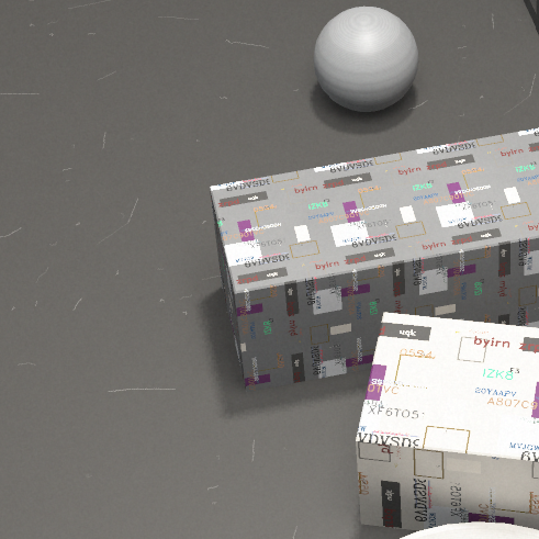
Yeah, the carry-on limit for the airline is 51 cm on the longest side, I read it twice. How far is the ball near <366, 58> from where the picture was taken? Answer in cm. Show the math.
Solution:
Actual size ≈ 5.6 cm
Edges: (313, 59), (417, 59)
Size in pixels = 417 - 313 = 104 px
Focal length ≈ 2230 px
Depth = focal length × actual size / size in pixels = 2230 × 5.6 / 104 = 120.1 cm
